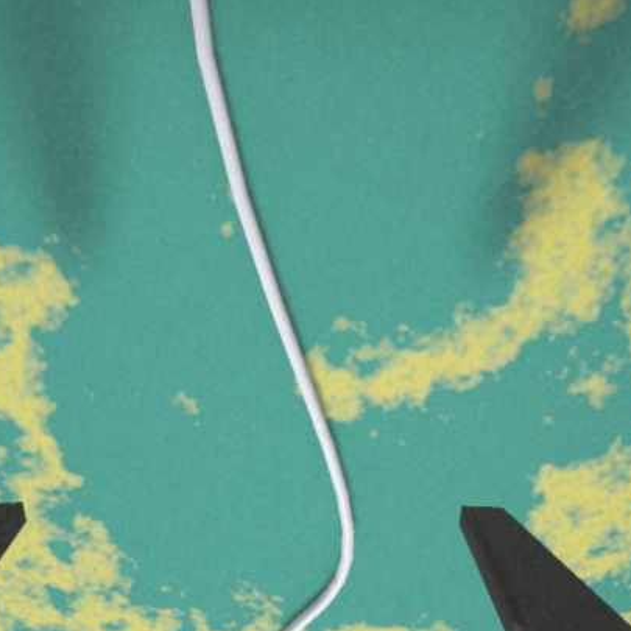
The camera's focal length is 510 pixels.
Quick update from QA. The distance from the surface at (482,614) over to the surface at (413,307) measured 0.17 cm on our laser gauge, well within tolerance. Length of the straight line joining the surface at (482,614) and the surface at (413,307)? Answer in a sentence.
That 0.17 cm doesn't fit this picture. I'd estimate 11.9 cm.
